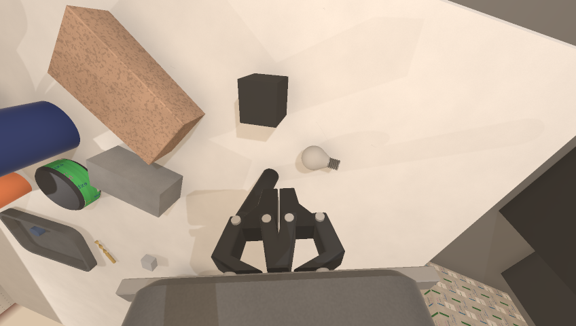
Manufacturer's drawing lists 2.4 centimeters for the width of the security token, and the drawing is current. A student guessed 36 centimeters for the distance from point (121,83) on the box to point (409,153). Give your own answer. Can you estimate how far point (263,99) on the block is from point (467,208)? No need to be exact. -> approx 24 centimeters
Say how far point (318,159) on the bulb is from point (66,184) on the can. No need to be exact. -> I'd say 38 centimeters.
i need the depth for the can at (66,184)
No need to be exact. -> It's 32 centimeters away.
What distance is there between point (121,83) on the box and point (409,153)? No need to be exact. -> It comes to 30 centimeters.
